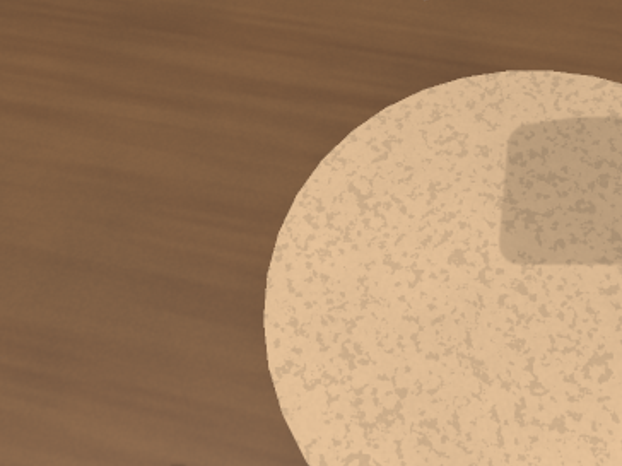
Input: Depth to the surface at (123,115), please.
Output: Around 0.167 m
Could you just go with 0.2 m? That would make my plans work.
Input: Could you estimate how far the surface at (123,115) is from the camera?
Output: Around 0.167 m
